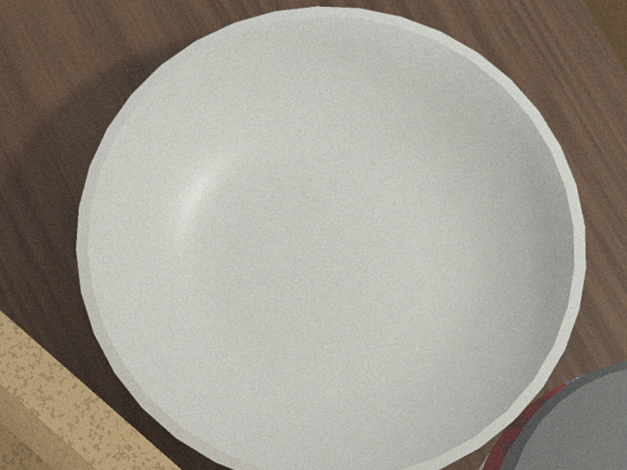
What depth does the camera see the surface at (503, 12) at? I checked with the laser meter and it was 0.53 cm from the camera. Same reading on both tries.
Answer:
That 0.53 cm doesn't fit this picture. I'd estimate 0.53m.
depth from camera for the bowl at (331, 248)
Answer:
0.5m.
